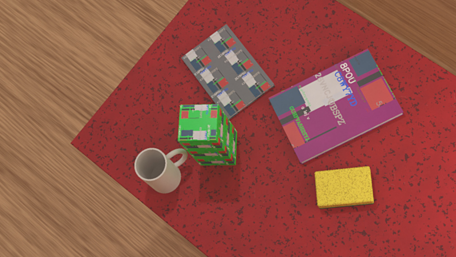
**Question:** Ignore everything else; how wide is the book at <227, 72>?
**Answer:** 0.12 m

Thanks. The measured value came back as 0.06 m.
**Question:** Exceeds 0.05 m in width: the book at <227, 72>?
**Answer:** Yep

